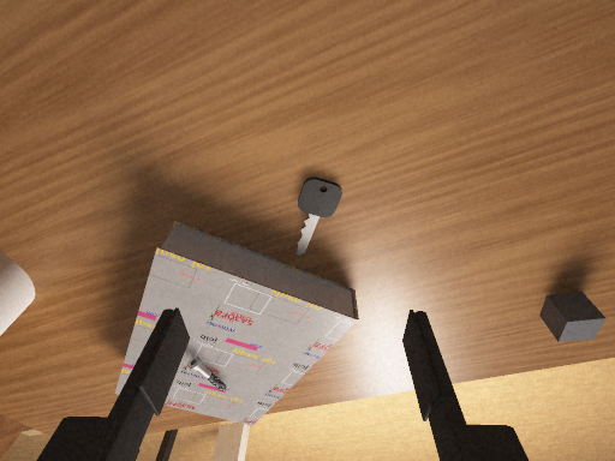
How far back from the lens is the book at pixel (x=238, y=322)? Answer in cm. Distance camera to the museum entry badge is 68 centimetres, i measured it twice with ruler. 21.1
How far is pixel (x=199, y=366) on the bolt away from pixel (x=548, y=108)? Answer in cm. 26.8
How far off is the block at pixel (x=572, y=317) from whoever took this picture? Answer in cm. 21
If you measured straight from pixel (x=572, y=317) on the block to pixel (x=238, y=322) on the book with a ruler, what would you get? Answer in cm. 22.6
